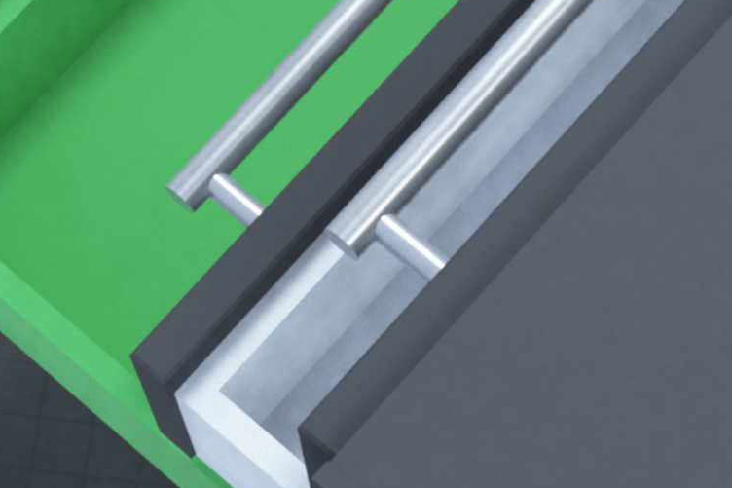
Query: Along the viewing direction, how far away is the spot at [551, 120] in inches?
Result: 33.1 inches
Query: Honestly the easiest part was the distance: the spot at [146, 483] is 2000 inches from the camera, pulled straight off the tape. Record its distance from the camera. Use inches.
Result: About 43.3 inches, going by the photo. Is 2000 inches a typo?
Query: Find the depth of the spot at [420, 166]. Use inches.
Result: 27.3 inches
